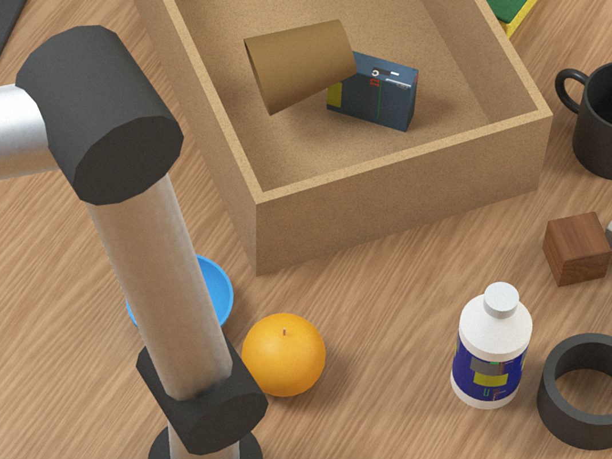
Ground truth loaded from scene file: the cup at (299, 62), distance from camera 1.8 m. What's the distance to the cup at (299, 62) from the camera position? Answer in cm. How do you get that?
Depth ≈ 180.0 cm (from the question)
So the depth is 180.0 cm.
